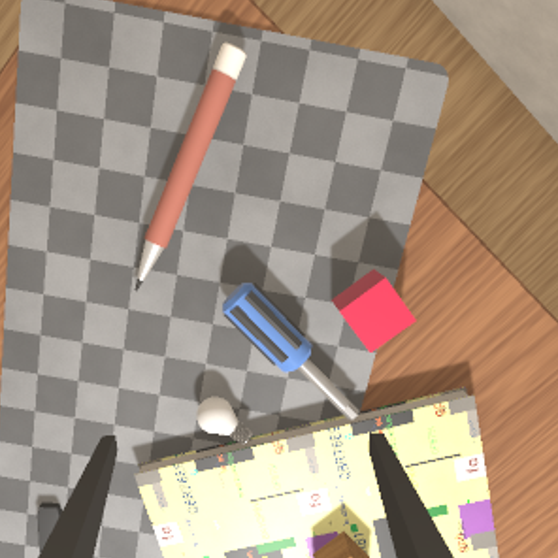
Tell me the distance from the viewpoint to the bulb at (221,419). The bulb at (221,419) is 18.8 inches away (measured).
18.8 inches
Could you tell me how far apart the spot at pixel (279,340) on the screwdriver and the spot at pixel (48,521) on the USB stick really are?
11.4 inches
